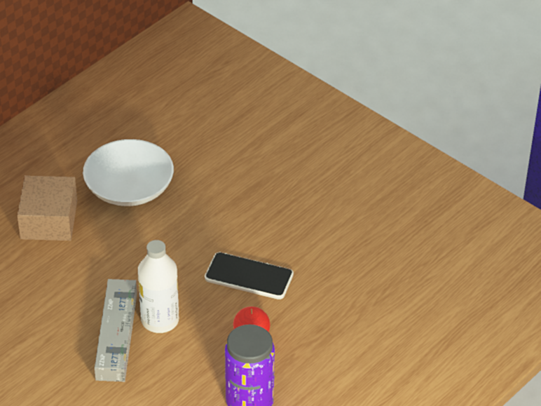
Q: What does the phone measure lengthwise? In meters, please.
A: 0.14m
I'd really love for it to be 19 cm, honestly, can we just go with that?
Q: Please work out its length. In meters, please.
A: 0.14m
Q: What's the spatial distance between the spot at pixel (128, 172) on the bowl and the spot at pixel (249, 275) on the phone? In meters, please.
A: 0.34m
